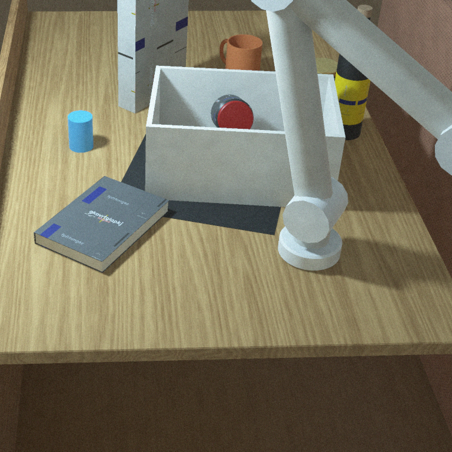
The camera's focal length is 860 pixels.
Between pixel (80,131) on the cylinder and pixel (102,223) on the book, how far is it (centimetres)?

30 cm

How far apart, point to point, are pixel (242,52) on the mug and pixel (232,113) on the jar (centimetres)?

39 cm

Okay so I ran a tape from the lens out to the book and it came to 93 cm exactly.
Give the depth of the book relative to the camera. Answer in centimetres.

93 cm

